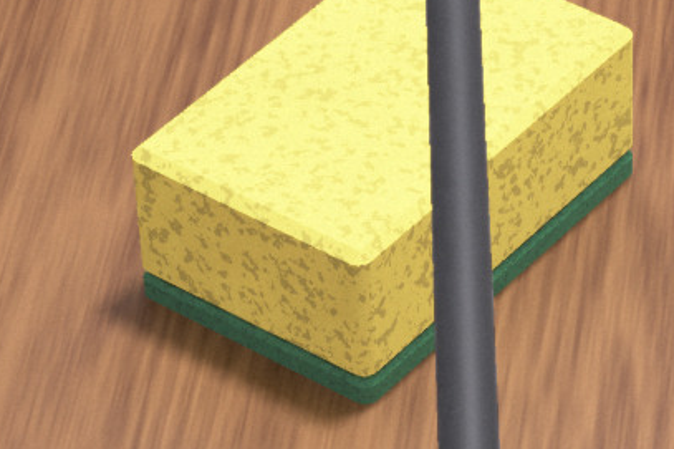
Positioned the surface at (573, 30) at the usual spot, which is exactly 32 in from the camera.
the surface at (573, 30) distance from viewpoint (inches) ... 32
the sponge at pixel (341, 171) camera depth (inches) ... 30.8
